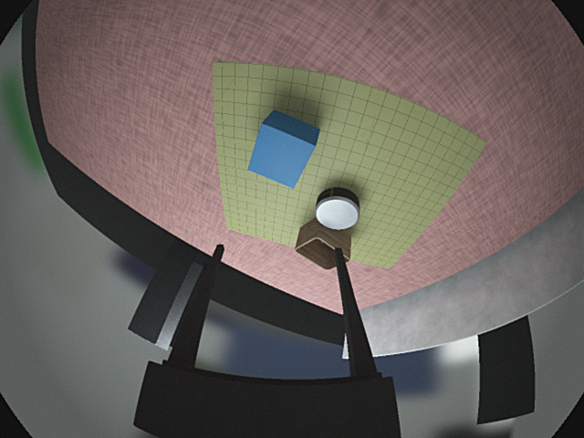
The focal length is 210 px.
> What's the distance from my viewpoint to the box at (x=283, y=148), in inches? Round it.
11 in
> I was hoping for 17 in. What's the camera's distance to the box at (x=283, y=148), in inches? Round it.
11 in
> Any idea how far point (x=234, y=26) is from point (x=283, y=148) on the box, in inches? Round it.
8 in
